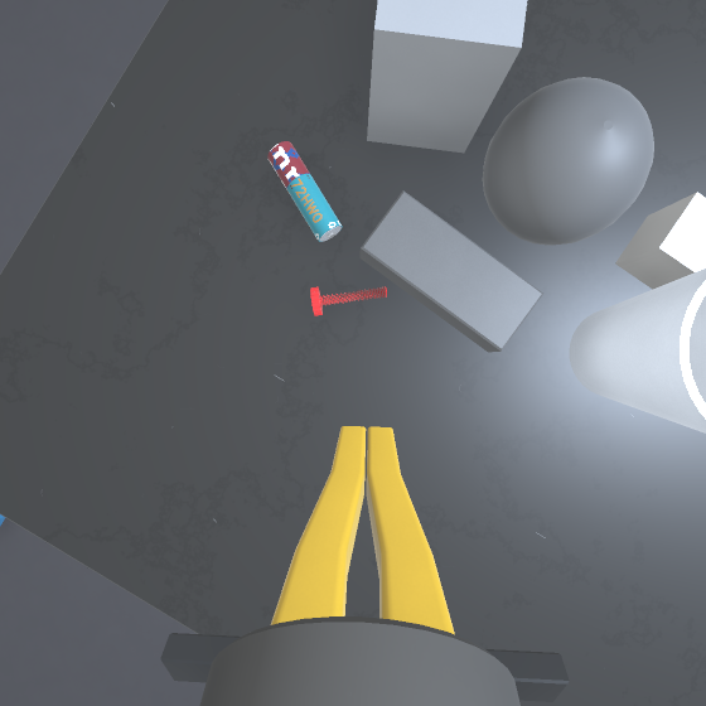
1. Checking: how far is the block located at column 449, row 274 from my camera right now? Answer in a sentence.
The z-distance from the camera to the block located at column 449, row 274 is 19.3 centimetres.
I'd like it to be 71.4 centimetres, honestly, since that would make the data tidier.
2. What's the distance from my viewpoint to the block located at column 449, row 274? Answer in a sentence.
In camera coordinates, the block located at column 449, row 274 has a depth of 19.3 centimetres.
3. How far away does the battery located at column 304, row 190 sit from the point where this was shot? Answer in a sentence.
The scene depth at the battery located at column 304, row 190 is 20 centimetres.
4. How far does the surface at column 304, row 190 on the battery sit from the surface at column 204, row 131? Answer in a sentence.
As the crow flies, the surface at column 304, row 190 on the battery to the surface at column 204, row 131 is 6.7 centimetres.
